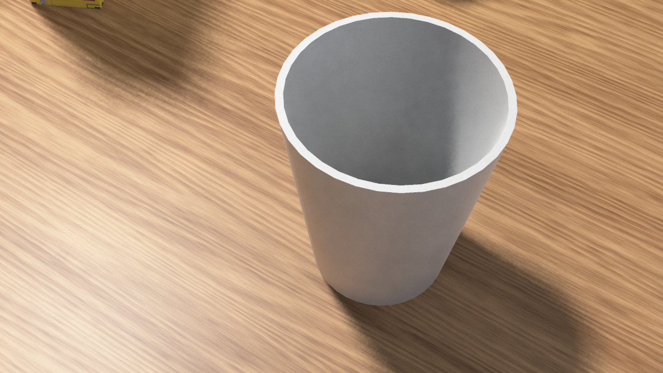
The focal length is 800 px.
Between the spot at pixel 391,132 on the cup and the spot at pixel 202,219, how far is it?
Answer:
around 98 mm
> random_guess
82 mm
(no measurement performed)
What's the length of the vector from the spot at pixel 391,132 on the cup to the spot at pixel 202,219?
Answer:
around 98 mm
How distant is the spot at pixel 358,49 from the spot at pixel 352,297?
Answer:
around 107 mm
